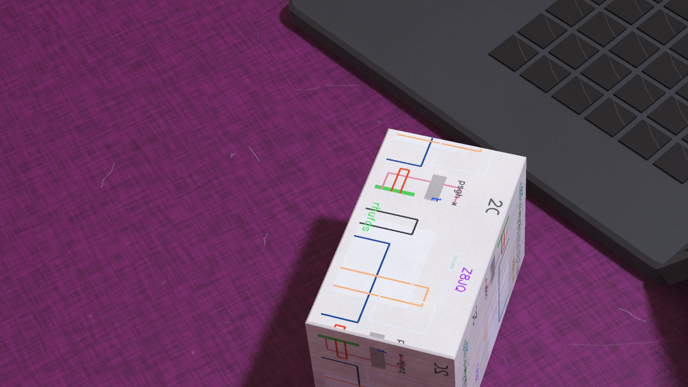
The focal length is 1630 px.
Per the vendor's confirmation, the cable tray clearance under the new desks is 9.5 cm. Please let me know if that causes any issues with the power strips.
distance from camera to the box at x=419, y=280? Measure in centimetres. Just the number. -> 59.6
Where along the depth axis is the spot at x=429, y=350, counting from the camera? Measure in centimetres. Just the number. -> 57.6
